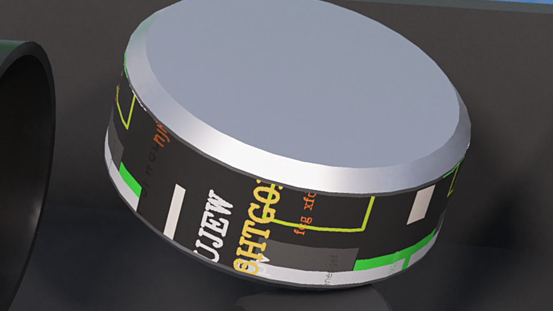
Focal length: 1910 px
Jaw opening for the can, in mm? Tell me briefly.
Close to 82 millimetres.
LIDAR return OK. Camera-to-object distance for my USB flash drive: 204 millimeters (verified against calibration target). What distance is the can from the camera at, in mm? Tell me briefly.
About 429 millimetres.
